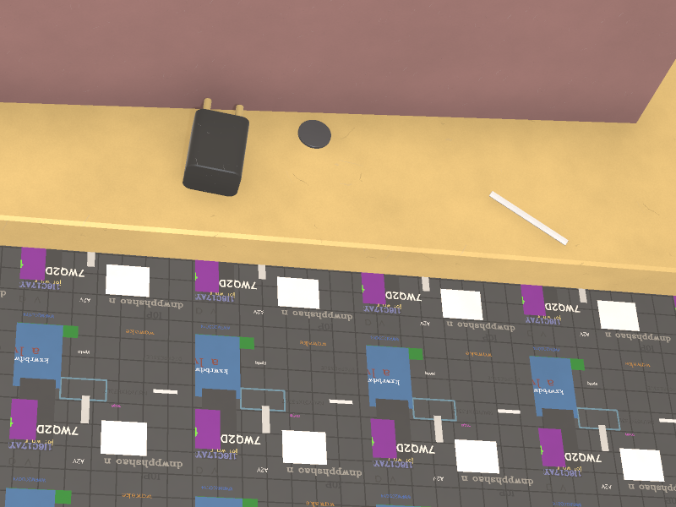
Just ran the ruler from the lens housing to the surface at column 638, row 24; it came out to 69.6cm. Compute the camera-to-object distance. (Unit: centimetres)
69.6
